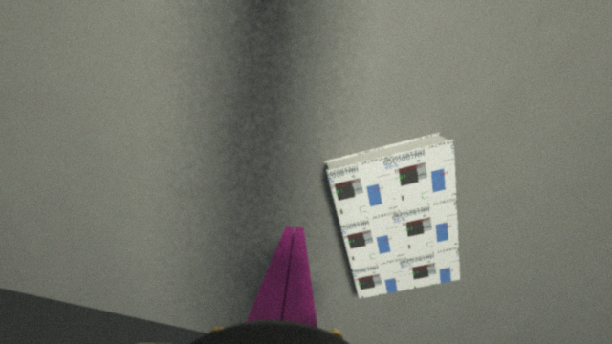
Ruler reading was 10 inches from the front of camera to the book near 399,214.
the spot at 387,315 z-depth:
14 inches
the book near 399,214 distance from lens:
10 inches
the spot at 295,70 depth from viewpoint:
9 inches
